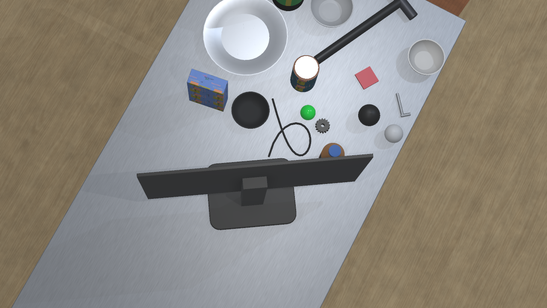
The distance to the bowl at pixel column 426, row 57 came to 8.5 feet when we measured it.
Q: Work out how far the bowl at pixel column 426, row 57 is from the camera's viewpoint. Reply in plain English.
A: The z-distance from the camera to the bowl at pixel column 426, row 57 is 8.5 feet.
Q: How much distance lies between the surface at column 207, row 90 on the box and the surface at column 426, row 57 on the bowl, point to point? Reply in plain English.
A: Between the surface at column 207, row 90 on the box and the surface at column 426, row 57 on the bowl, the distance is 2 feet.
